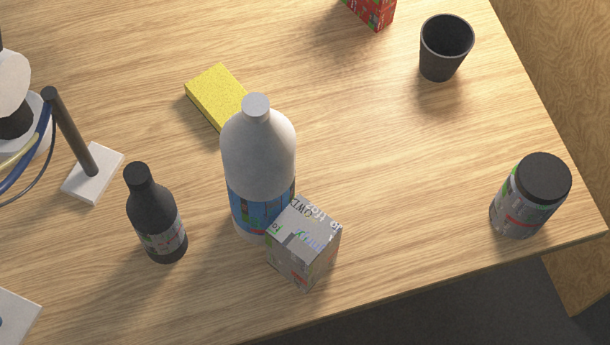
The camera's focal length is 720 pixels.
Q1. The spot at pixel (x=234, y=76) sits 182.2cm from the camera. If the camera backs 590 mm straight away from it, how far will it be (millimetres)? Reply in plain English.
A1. It works out to 2412 mm.

